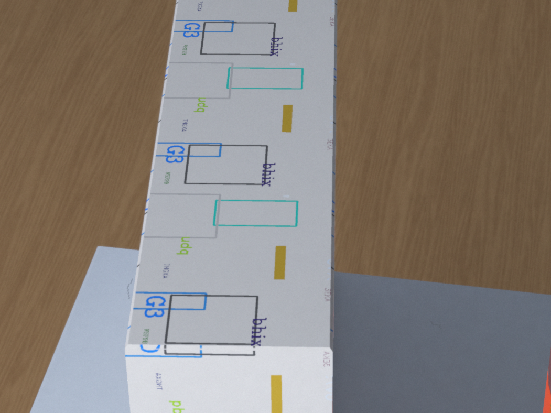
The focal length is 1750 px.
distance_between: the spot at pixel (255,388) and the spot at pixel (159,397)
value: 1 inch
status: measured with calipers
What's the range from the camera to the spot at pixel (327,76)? That's 21.2 inches.
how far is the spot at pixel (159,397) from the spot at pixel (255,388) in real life Using the given value, 1 inch.
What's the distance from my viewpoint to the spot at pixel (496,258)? 78.4 inches from the camera.
